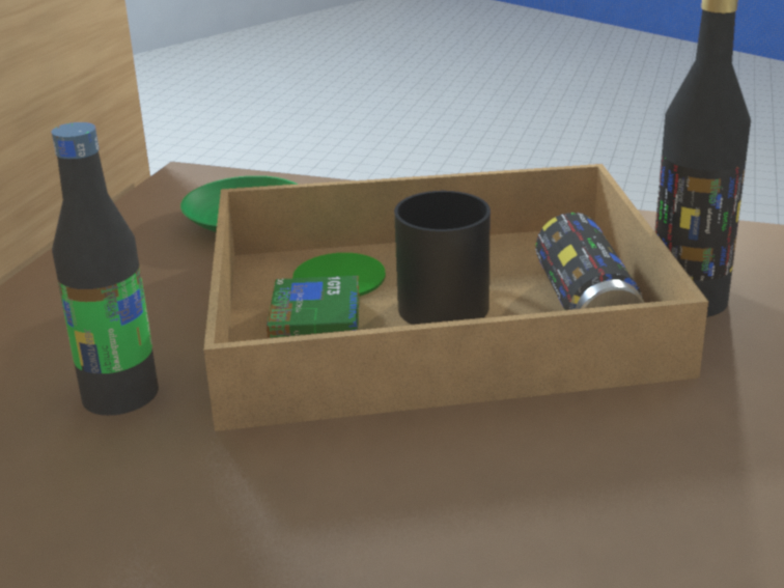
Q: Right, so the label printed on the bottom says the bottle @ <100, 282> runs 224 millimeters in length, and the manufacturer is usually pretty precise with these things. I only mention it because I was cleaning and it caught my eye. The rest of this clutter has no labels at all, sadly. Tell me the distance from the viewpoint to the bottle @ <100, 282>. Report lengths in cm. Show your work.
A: Physical size ~ 22.4 cm (given)
Edge pixels: (70, 124), (125, 413)
Apparent size = sqrt((125 - 70)**2 + (413 - 124)**2) = 294 px
Focal length ~ 1020 px
Distance = focal length * physical size / apparent size = 1020 * 22.4 / 294 = 77.7 cm
